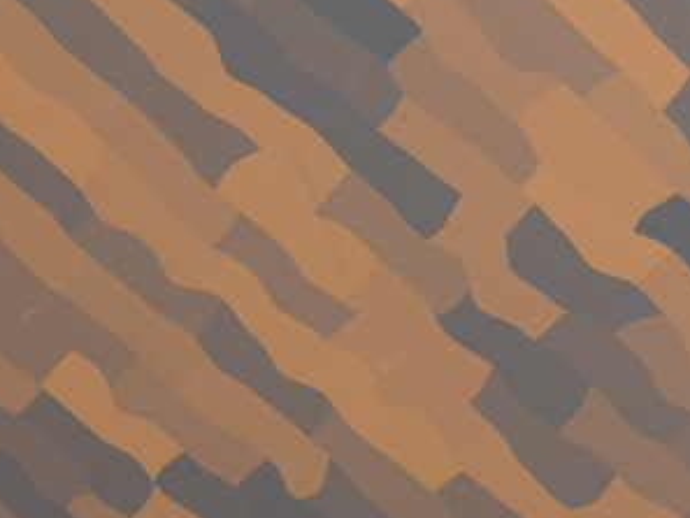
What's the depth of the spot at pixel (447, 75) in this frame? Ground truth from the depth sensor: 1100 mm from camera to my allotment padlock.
245 mm.
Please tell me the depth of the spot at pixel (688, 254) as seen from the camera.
251 mm.
